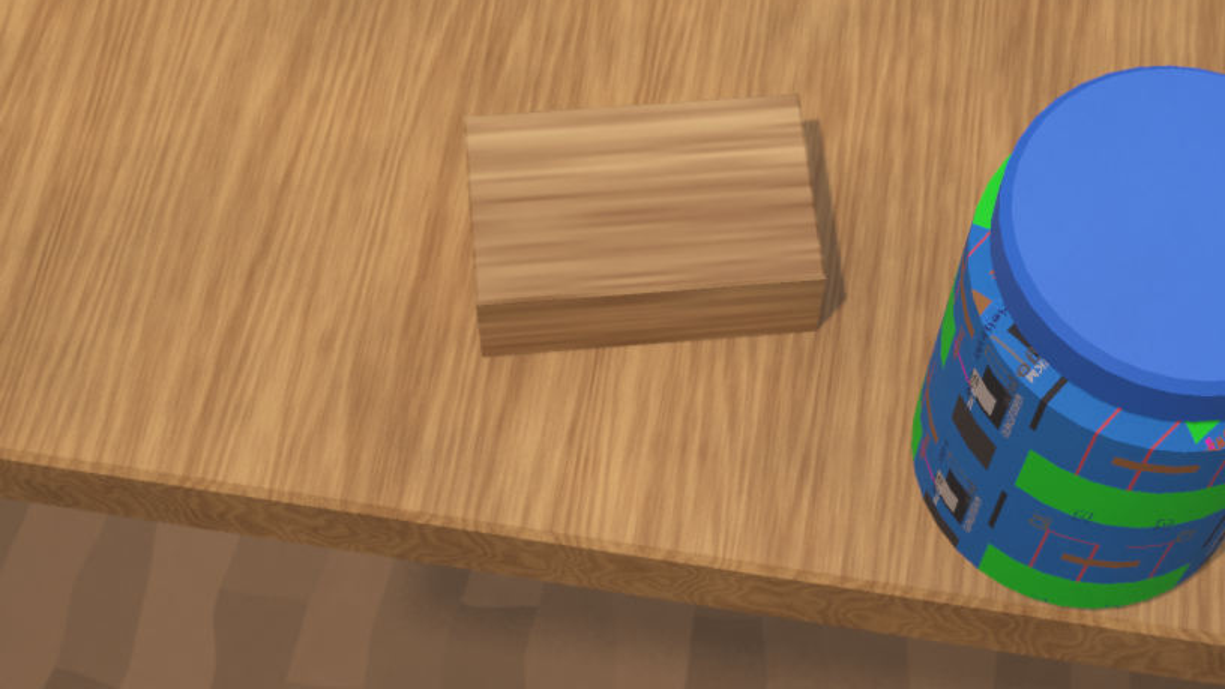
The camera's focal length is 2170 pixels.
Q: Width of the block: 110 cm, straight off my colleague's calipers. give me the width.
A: About 6 cm, going by the photo. Is 110 cm a typo?
